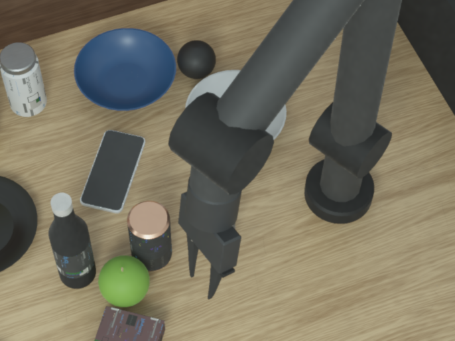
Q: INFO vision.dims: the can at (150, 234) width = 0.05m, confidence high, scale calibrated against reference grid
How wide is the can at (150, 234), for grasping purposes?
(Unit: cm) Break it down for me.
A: Real span = 5.0 cm (given)
There's nothing to calculate: the width is 5.0 cm.
